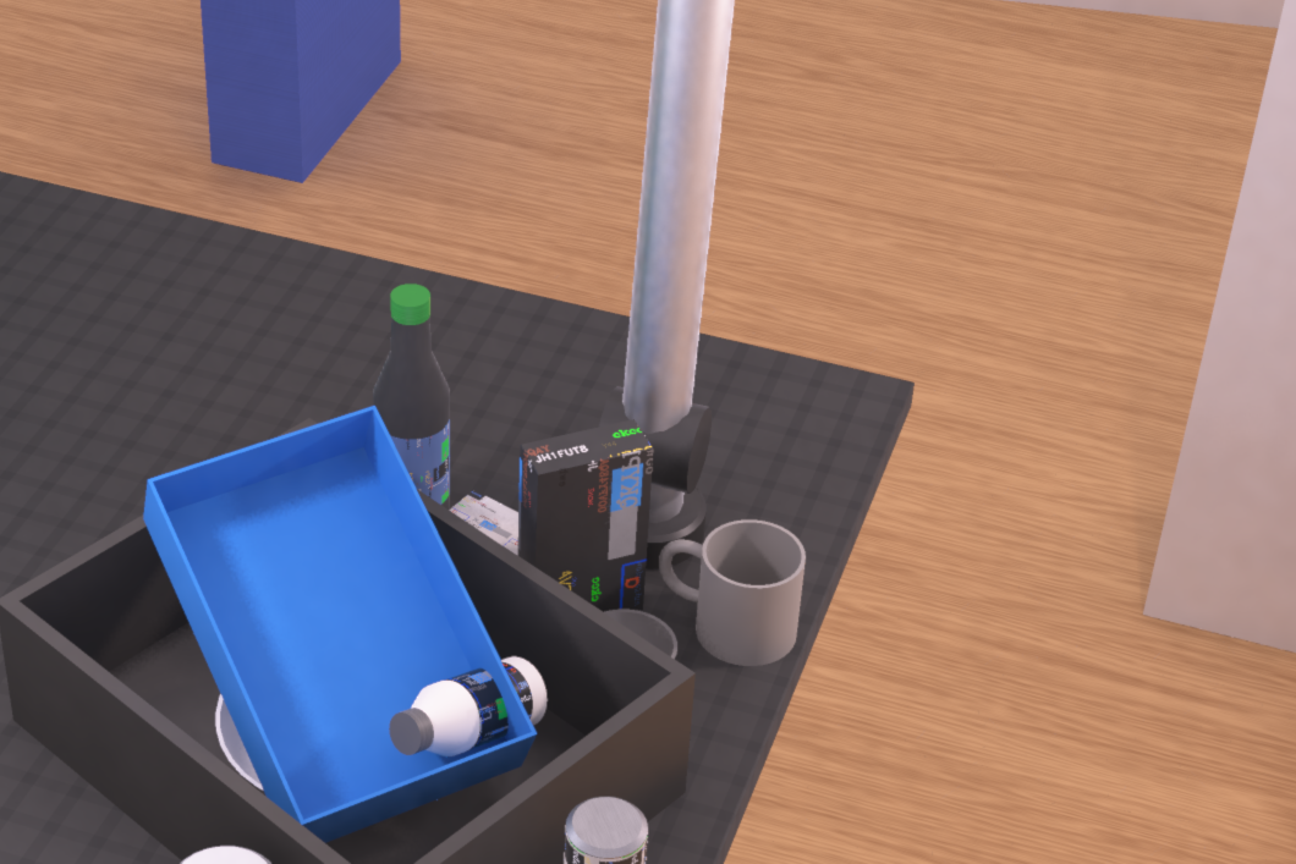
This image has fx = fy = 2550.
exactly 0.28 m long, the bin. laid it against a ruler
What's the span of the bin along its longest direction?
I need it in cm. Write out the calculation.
Real span = 28.0 cm, as given
So the length is 28.0 cm.
